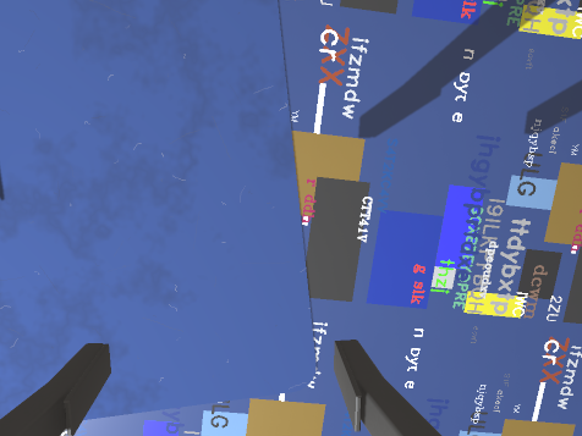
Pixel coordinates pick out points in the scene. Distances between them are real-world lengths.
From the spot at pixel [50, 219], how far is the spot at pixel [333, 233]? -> 15 cm
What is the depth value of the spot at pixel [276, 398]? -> 23.6 cm
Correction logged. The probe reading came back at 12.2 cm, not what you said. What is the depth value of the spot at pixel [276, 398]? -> 12.2 cm
